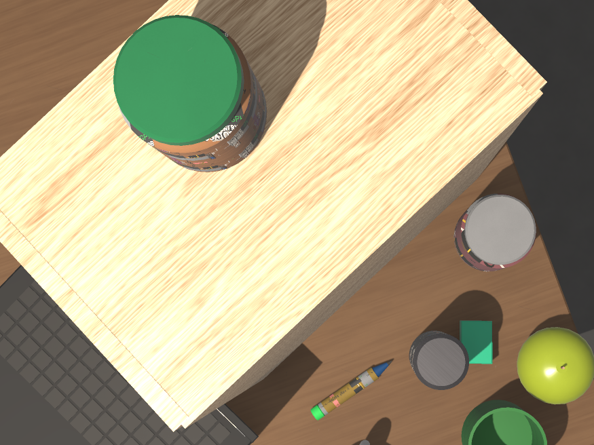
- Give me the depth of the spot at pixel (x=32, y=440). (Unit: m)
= 1.173
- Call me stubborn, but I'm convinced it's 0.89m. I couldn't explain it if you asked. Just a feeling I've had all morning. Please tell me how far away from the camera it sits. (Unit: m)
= 1.173
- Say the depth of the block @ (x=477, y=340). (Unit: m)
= 1.13
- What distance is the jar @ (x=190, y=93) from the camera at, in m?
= 0.596
